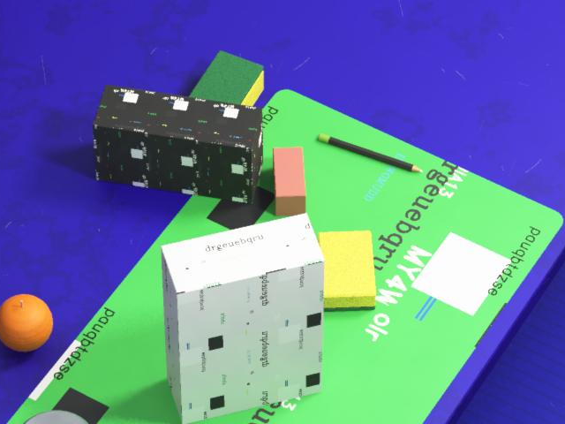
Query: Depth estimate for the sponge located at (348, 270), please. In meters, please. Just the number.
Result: 3.18
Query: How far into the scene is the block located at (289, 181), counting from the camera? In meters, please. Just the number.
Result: 3.25
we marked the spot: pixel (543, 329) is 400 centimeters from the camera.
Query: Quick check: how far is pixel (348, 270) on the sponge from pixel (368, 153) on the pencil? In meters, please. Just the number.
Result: 0.19
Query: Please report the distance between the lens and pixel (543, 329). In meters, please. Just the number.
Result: 4
